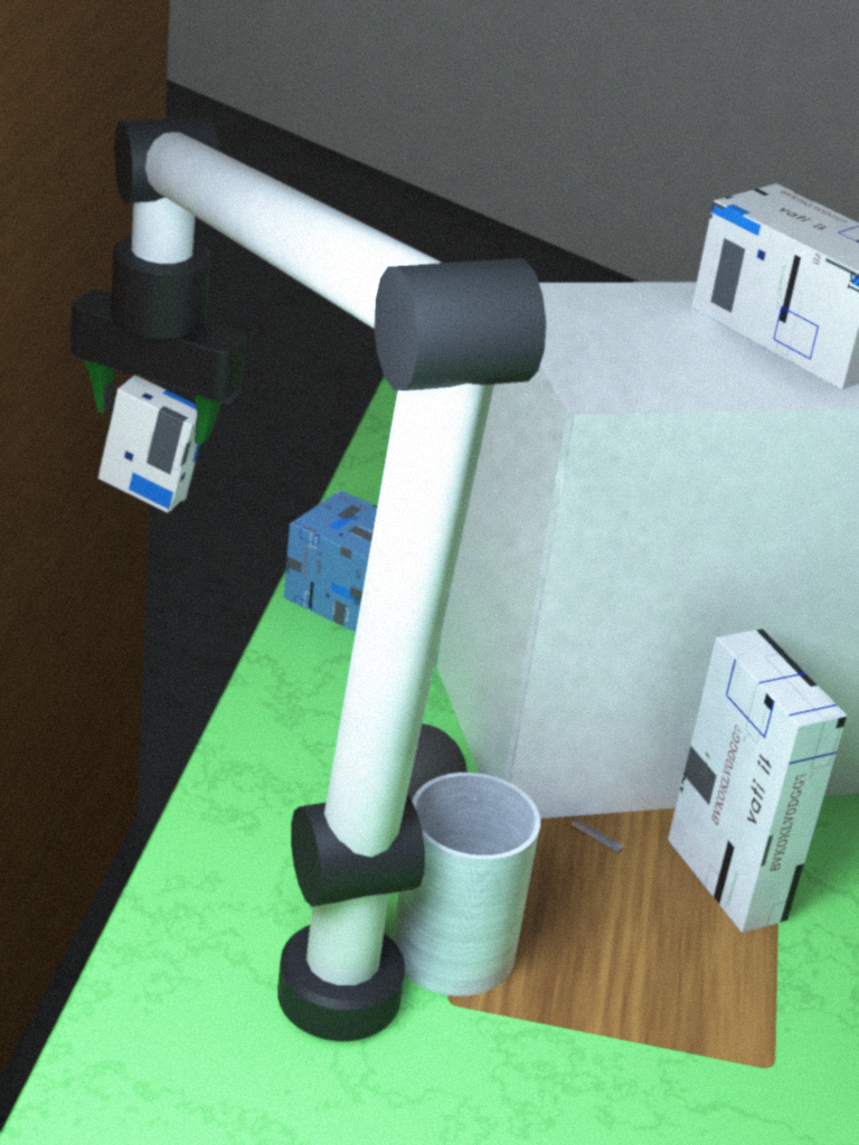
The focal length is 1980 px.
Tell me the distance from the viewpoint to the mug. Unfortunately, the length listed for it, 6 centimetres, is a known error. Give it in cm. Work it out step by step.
Actual size ~ 14.0 cm
Edge pixels: (449, 995), (481, 773)
Size in the image = sqrt((481 - 449)**2 + (995 - 773)**2) = 224 px
Depth = focal length * actual size / size in the image = 1980 * 14.0 / 224 = 123.8 cm
